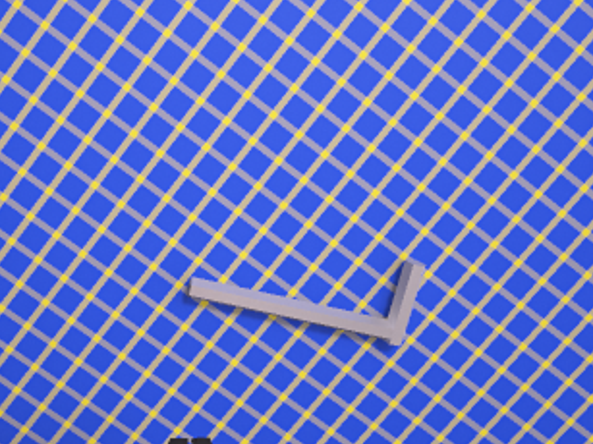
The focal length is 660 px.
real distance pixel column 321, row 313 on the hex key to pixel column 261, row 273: 19 millimeters
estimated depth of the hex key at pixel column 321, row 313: 184 millimeters
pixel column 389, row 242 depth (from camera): 187 millimeters
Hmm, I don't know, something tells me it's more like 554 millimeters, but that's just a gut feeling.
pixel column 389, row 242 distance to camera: 187 millimeters
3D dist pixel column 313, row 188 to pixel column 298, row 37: 40 millimeters
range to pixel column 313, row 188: 179 millimeters
